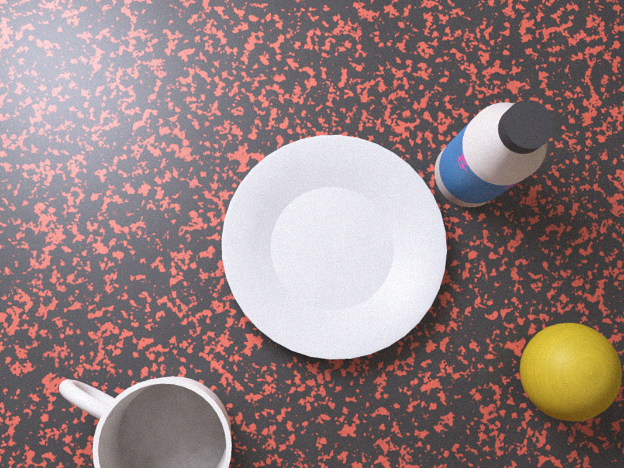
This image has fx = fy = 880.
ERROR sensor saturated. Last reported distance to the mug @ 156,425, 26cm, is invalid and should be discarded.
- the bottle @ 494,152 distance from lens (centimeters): 54.8
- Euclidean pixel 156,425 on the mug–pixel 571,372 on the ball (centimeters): 28.1
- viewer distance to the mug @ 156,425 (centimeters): 60.6
